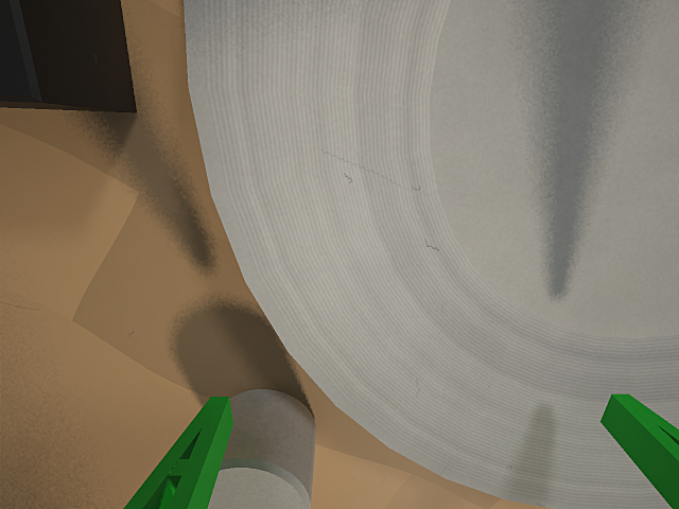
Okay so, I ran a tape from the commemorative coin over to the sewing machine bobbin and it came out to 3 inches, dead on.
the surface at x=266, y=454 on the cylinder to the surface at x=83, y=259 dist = 2.8 inches.
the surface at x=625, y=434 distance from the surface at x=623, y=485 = 1.5 inches.
